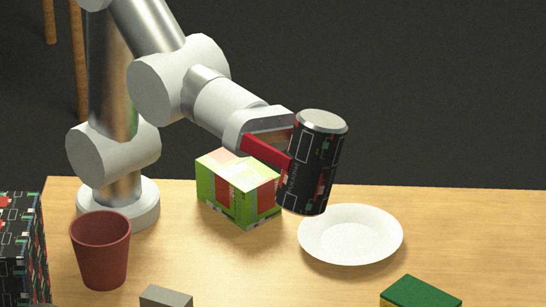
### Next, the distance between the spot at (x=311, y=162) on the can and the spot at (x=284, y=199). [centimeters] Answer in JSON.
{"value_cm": 6}

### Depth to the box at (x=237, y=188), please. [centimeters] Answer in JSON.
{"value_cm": 250}

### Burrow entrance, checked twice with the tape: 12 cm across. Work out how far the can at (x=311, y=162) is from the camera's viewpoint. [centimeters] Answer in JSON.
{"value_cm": 211}

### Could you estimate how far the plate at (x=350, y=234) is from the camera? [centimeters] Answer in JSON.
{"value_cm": 251}

